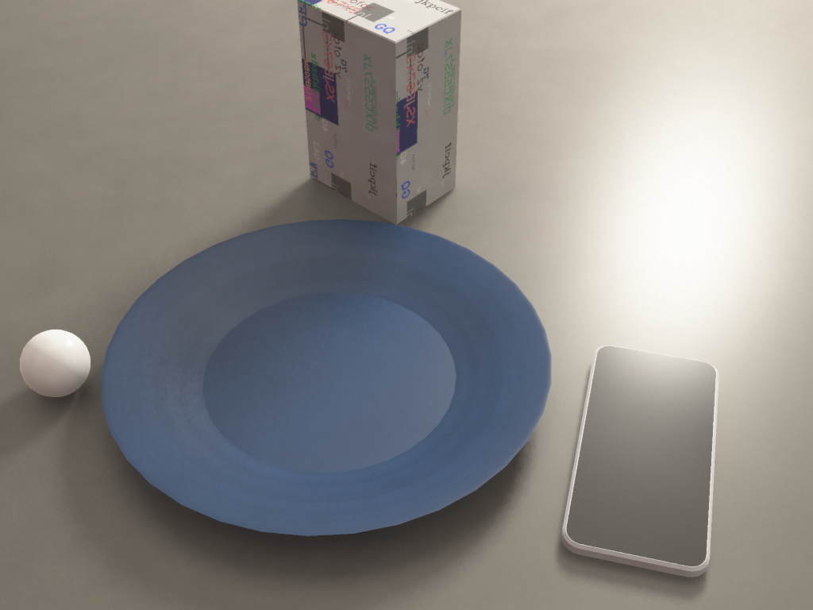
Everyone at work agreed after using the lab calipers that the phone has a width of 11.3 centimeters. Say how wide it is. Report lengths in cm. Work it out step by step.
Physical span = 11.3 cm (given)
So the width is 11.3 cm.
